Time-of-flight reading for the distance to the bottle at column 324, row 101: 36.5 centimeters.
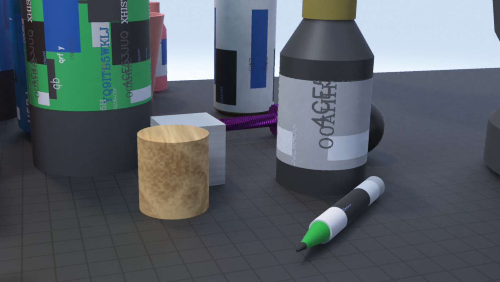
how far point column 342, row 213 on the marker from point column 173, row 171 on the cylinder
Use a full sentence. From point column 342, row 213 on the marker to point column 173, row 171 on the cylinder it is 9.4 centimeters.
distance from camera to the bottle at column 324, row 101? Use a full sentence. Seen from the camera, the bottle at column 324, row 101 lies at a depth of 36.5 centimeters.
